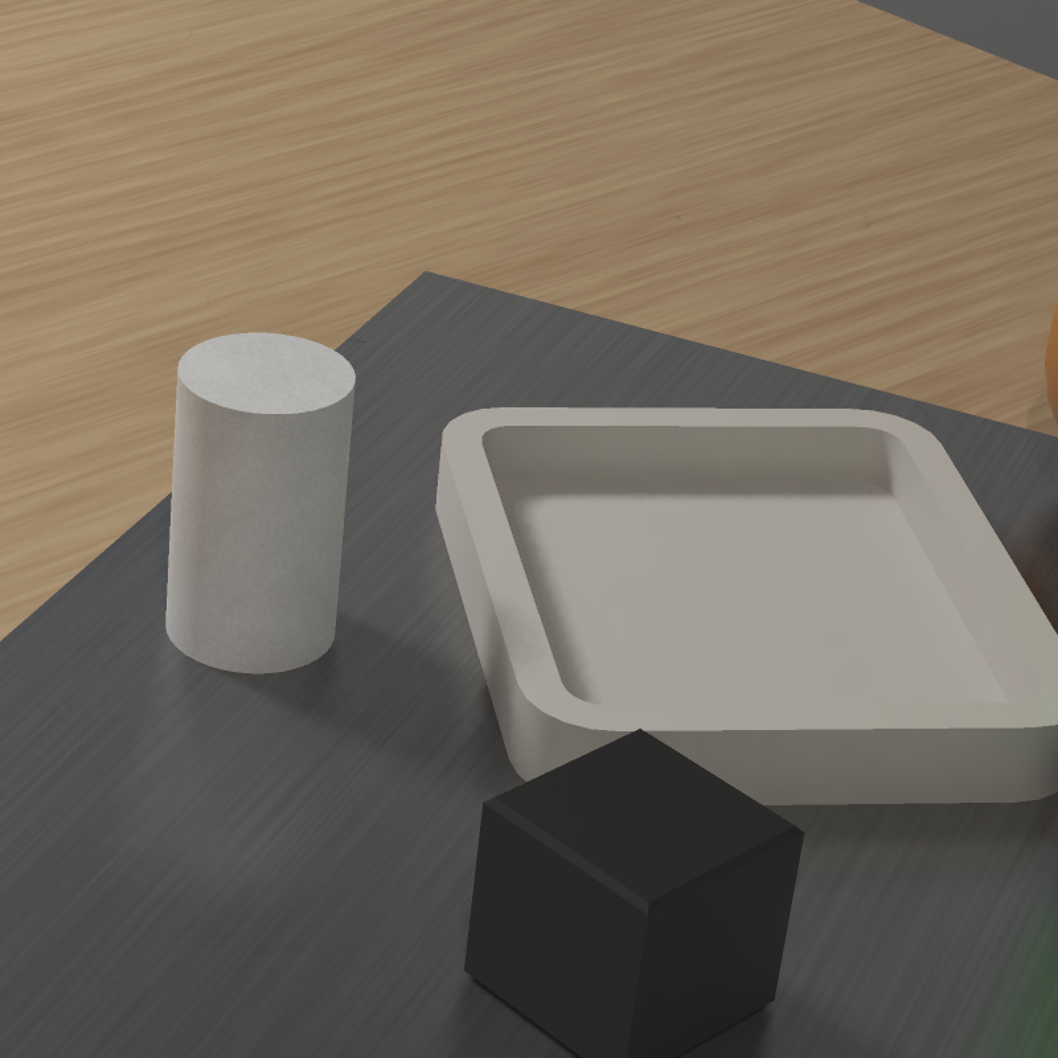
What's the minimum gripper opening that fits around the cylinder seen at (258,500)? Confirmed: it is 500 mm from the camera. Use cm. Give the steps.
Depth ≈ 50.0 cm (given)
Edge pixels: (172, 498), (344, 507)
Size in pixels = √((344 - 172)² + (507 - 498)²) = 172 px
Focal length ≈ 3010 px
Physical size = depth × size in pixels / focal length = 50.0 × 172 / 3010 = 2.9 cm
